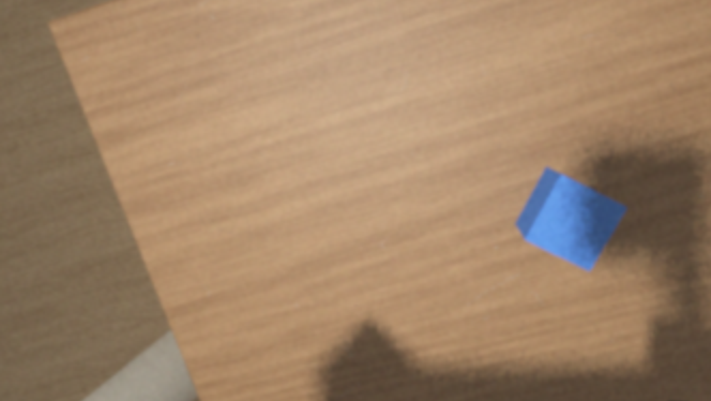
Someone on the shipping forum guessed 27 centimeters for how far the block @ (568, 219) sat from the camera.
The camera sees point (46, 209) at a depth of 118.7 centimeters.
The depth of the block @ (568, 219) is 21.1 centimeters.
